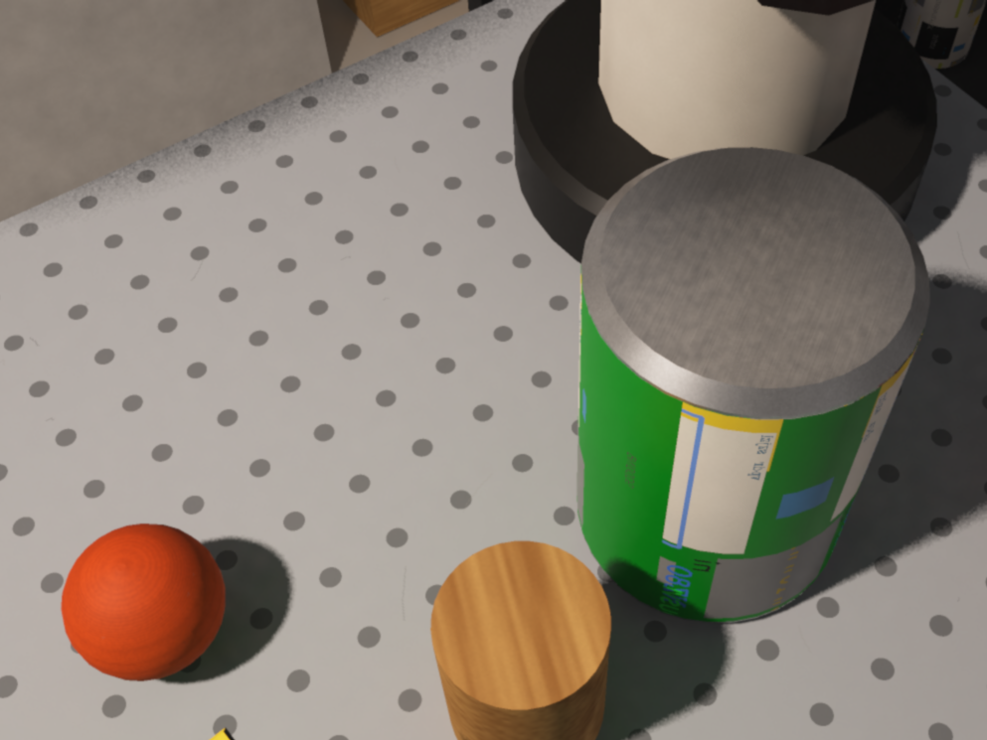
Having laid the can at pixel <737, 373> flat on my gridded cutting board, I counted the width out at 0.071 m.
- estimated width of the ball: 0.038 m.
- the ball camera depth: 0.291 m.
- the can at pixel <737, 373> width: 0.071 m.
